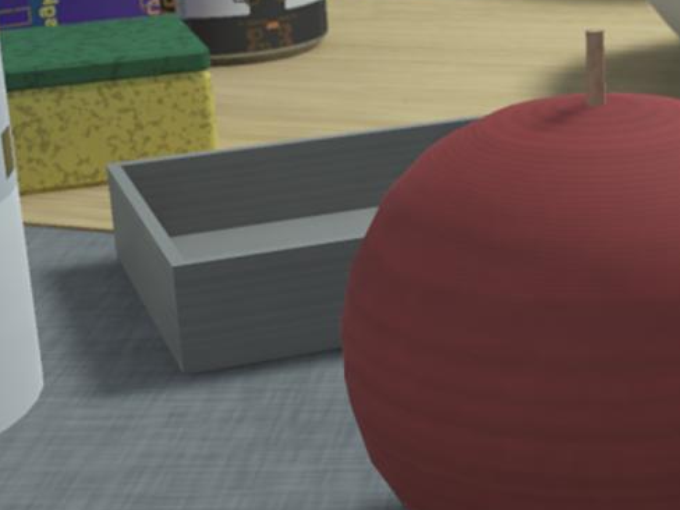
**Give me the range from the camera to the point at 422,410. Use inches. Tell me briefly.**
8.3 in.

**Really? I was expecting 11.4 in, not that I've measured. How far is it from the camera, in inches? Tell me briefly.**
Depth: 8.3 in.

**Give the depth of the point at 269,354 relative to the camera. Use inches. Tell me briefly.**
Looks like 12.8 in.

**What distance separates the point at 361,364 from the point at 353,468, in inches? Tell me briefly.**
Estimated: 2.4 in.

